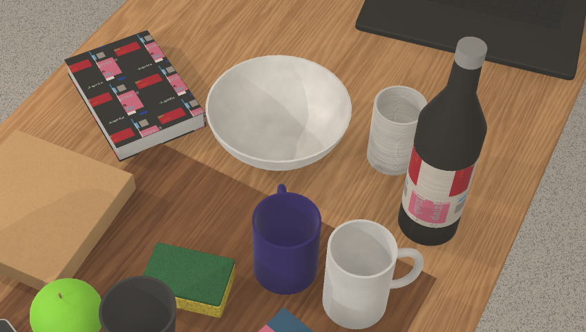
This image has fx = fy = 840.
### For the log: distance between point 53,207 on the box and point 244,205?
It's about 0.237 m.

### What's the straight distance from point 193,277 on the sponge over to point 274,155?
About 0.231 m.

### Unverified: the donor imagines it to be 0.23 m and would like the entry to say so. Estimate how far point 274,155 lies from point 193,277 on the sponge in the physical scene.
Looks like 0.231 m.

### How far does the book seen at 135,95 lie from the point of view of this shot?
1.155 m or so.

